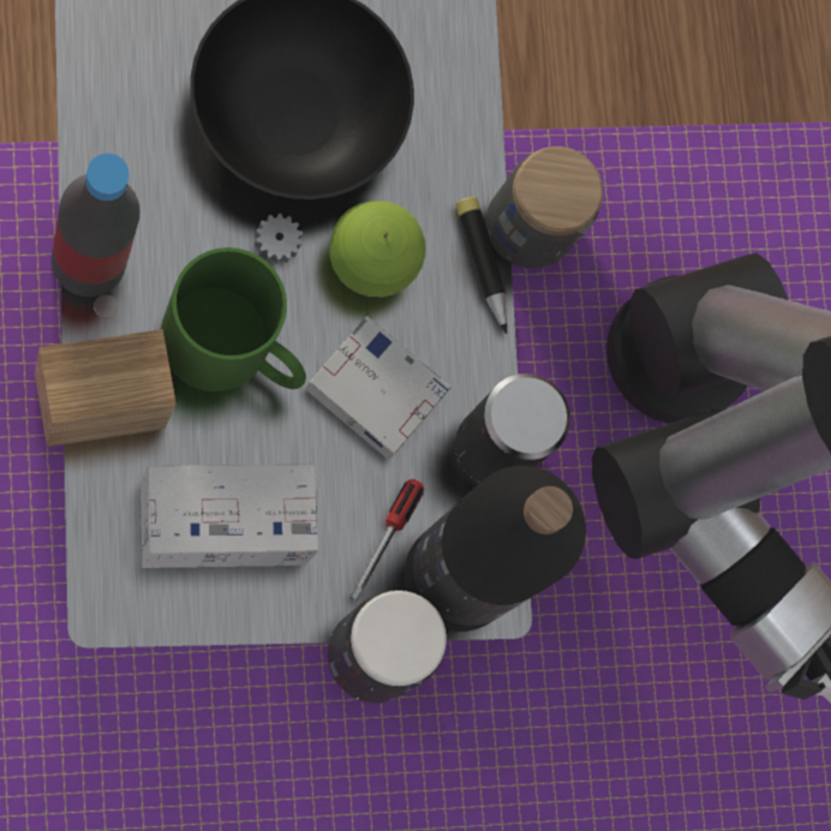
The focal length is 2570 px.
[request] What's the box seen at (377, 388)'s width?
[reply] 9 cm
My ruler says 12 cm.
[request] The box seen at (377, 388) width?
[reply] 12 cm
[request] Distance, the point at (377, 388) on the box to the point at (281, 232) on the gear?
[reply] 21 cm
